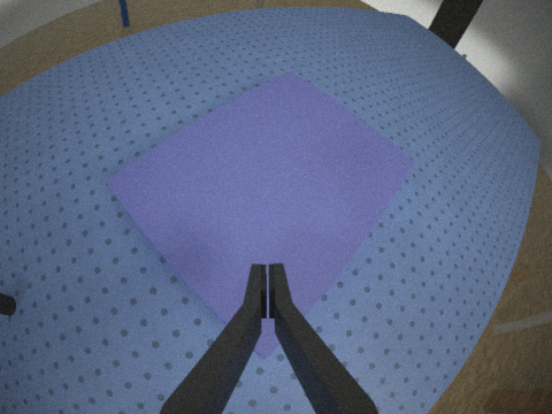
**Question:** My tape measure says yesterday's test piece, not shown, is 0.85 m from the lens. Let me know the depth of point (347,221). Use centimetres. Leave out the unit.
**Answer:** 20.3

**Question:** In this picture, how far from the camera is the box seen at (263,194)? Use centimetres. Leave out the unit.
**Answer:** 19.9

